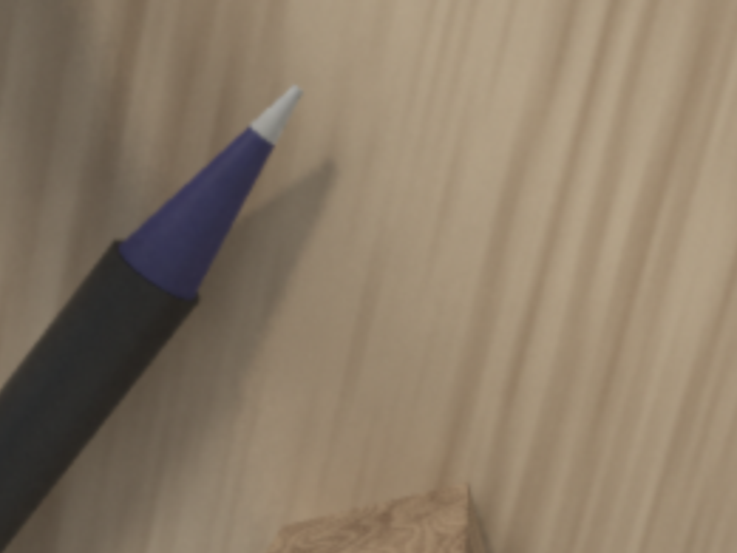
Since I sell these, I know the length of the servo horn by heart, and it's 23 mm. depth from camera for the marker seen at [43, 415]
about 153 mm

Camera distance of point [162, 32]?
about 163 mm

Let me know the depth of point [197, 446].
about 168 mm

